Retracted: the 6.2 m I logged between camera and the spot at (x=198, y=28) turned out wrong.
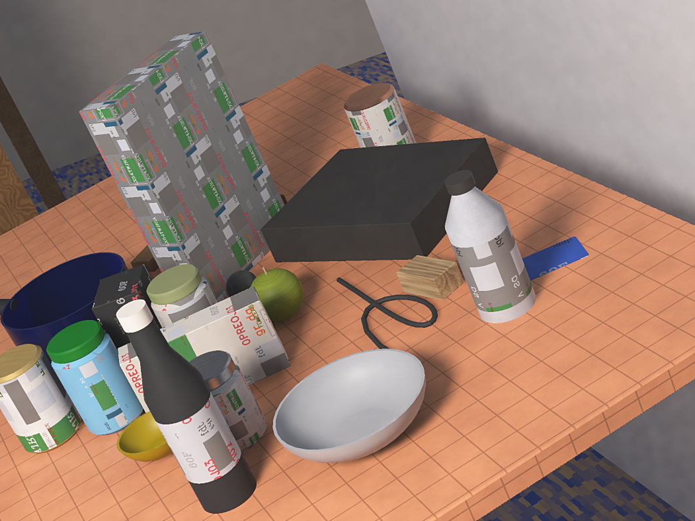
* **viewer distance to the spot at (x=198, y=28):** 4.97 m.
